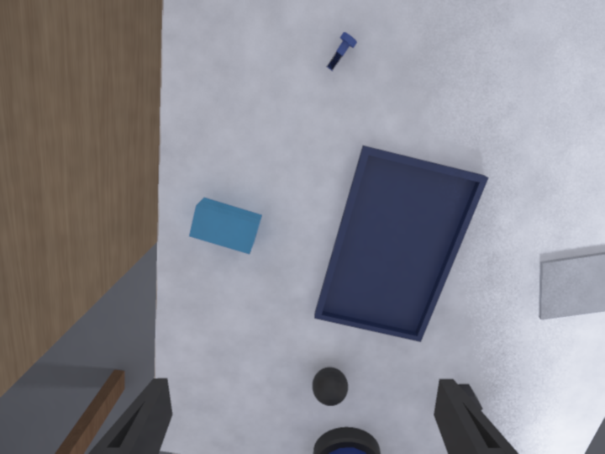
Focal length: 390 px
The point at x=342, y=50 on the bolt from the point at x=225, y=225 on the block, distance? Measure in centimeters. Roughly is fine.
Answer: About 20cm.
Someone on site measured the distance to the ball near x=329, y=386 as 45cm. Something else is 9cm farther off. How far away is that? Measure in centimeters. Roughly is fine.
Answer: 54cm.
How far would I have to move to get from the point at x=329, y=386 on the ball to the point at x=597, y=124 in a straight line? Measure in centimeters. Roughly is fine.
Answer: About 39cm.
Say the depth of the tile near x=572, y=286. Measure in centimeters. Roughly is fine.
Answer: About 43cm.
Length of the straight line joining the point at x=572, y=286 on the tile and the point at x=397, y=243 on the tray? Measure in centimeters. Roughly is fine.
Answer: About 20cm.
